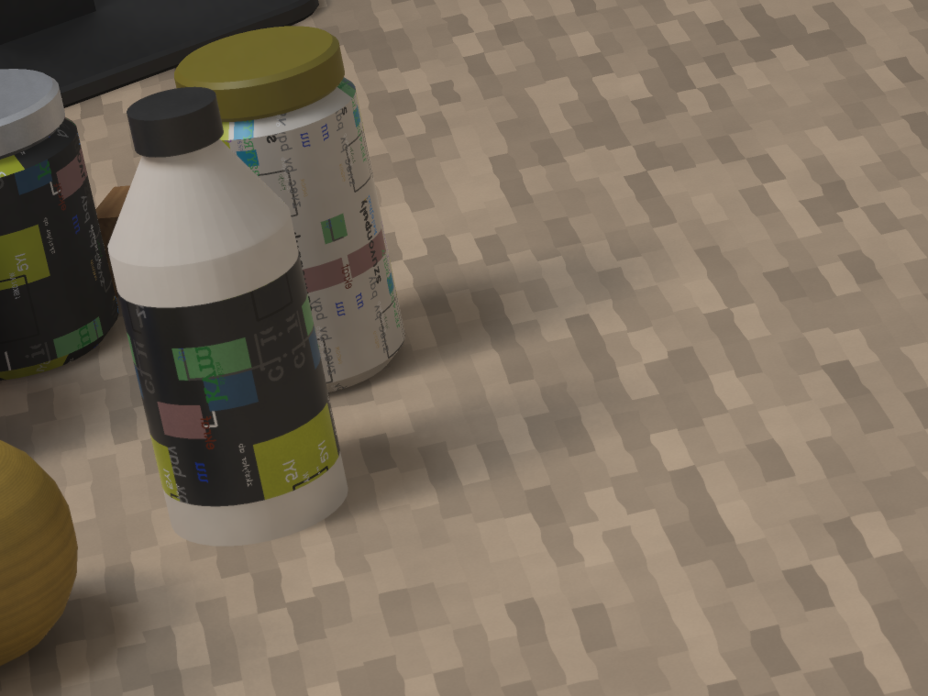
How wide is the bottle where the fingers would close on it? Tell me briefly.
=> Somewhere near 0.06m.
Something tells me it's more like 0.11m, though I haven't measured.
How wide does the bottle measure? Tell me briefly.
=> Approximately 0.06m.
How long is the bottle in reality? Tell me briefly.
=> Approximately 0.15m.
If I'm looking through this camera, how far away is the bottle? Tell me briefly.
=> Maybe 1.29m.
